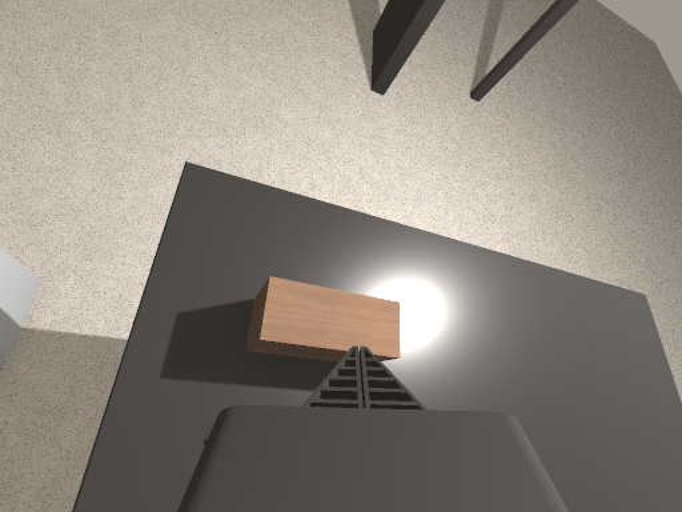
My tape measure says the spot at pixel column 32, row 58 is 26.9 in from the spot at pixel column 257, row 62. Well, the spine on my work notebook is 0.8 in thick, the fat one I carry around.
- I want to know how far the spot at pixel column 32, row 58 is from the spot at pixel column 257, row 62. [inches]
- 26.9 in
